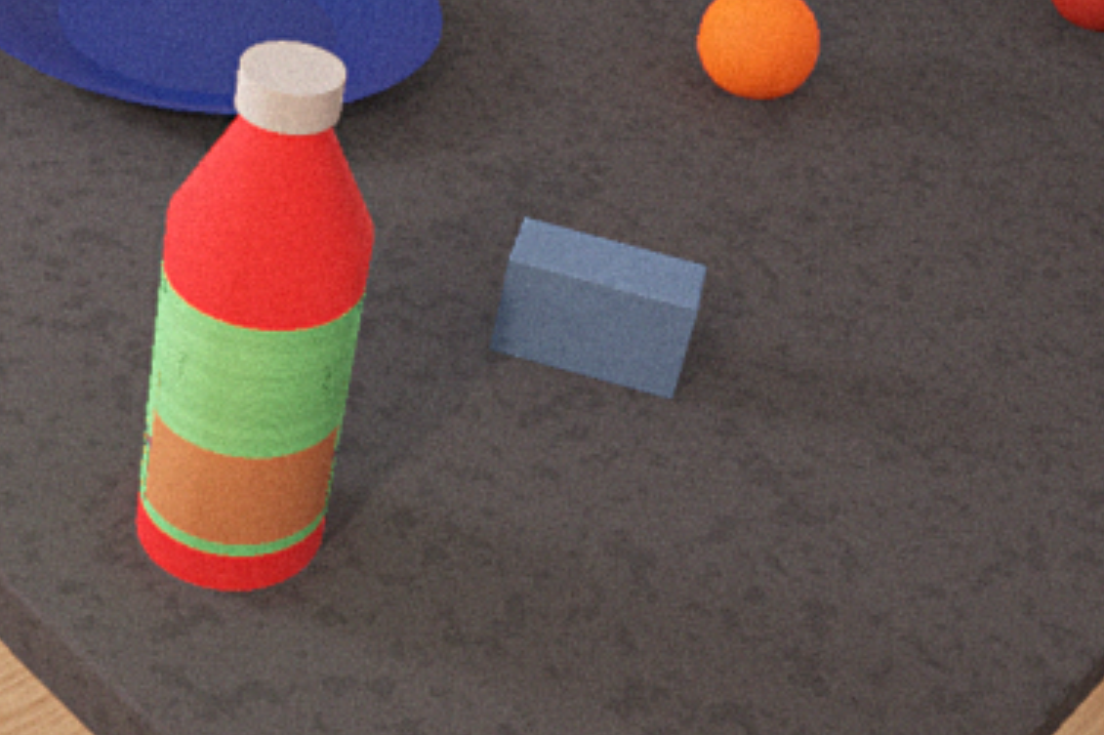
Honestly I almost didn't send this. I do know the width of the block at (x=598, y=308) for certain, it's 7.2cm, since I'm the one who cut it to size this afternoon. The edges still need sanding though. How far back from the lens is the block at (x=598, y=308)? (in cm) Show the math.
Real size = 7.2 cm (given)
Edges: (506, 283), (689, 333)
Apparent size = √((689 - 506)² + (333 - 283)²) = 190 px
Focal length ≈ 1850 px
Distance = focal length × real size / apparent size = 1850 × 7.2 / 190 = 70.1 cm
